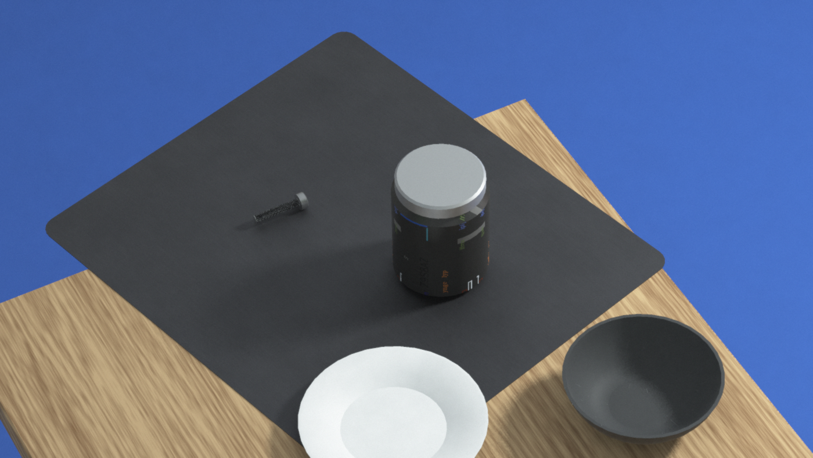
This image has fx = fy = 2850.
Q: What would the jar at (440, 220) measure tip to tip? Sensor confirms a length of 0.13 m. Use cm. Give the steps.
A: True size = 13.0 cm (as stated)
So the length is 13.0 cm.
